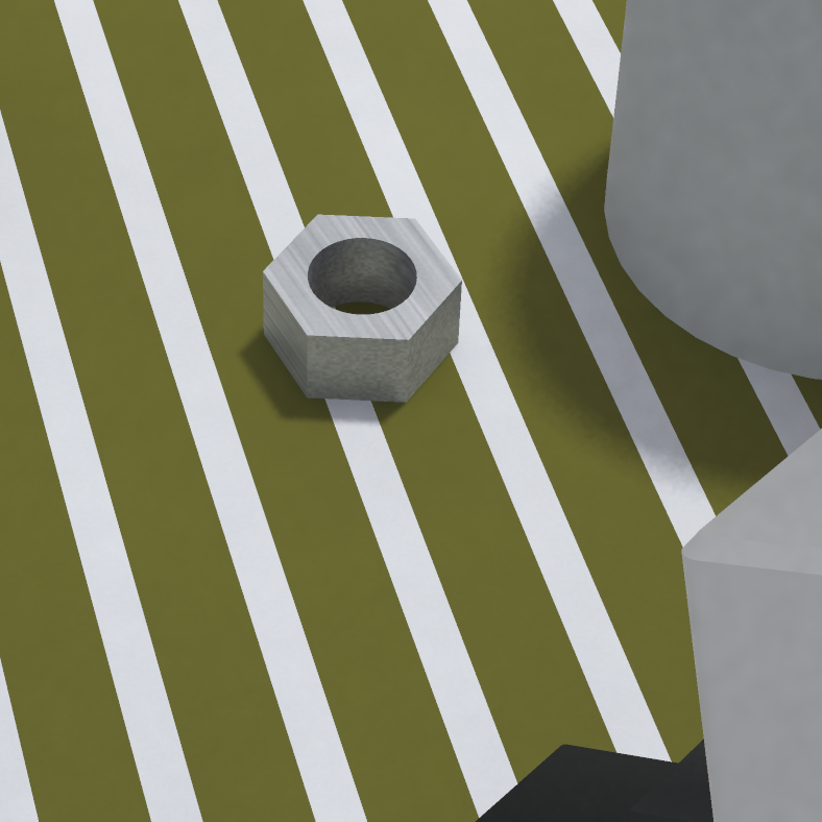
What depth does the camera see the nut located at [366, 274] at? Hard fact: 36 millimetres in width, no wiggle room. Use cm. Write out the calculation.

True span ≈ 3.6 cm (given)
Edges: (263, 304), (458, 312)
Span in the image = √((458 − 263)² + (312 − 304)²) = 195 px
Focal length ≈ 2720 px
Depth = focal length × true span / span in the image = 2720 × 3.6 / 195 = 50.2 cm
